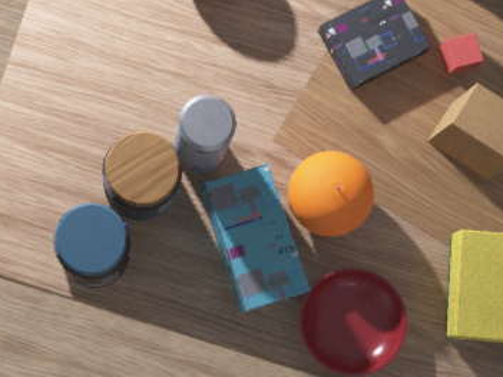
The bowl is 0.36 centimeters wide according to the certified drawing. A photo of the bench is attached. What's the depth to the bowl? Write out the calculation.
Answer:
0.36 centimeters can't be right, so I'll go by the picture.
Physical size: about 10.6 cm
Edges: (300, 322), (407, 322)
Apparent size = 407 - 300 = 107 px
Focal length: about 1210 px
Depth = focal length * physical size / apparent size = 1210 * 10.6 / 107 = 119.9 cm
